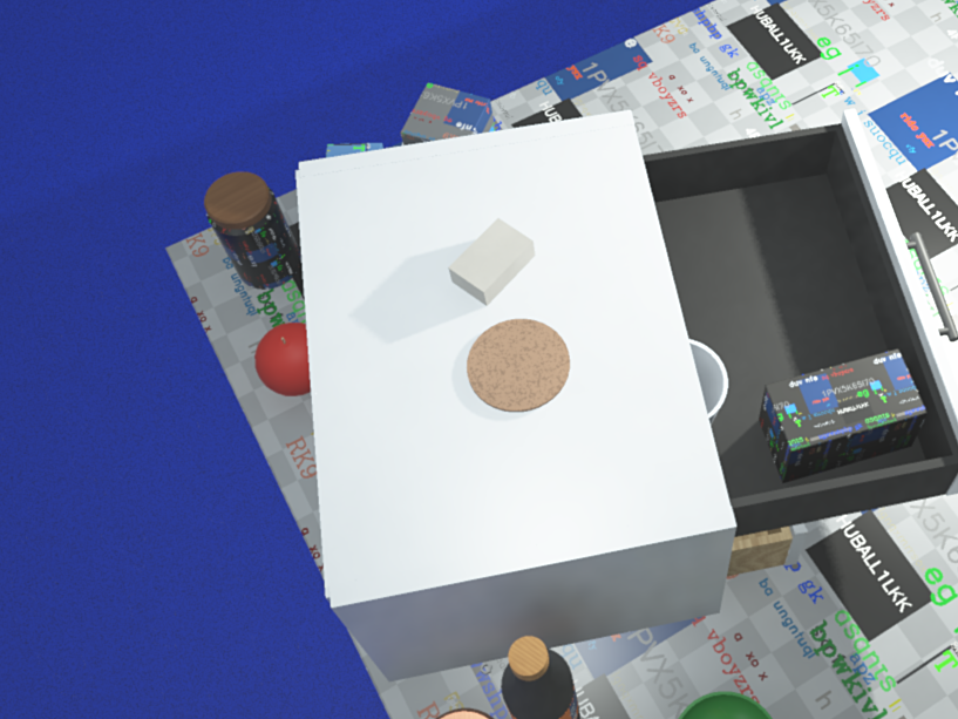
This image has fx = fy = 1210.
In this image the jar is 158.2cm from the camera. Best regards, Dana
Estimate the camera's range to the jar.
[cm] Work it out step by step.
Distance from the camera ≈ 158.2 cm (your figure)
No estimate is needed, so the answer is 158.2 cm.
